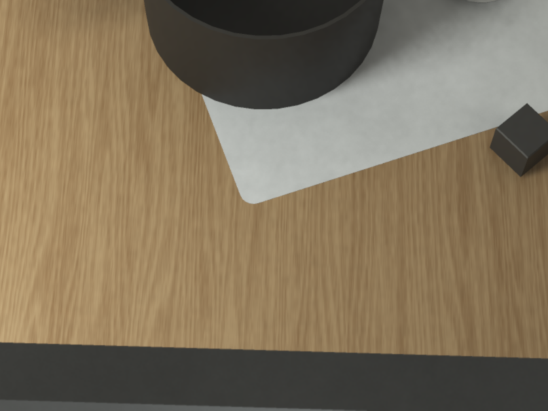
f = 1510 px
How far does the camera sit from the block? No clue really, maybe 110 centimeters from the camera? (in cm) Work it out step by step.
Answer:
Physical size ≈ 4.3 cm
Edge pixels: (504, 121), (543, 158)
Apparent size = √((543 - 504)² + (158 - 121)²) = 54 px
Depth = focal length · physical size / apparent size = 1510 · 4.3 / 54 = 120.2 cm
